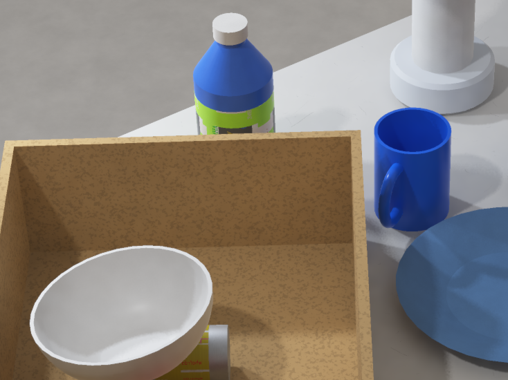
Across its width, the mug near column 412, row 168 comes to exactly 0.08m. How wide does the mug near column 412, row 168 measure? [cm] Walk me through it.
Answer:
Real span ~ 8.0 cm, as given
So the width is 8.0 cm.
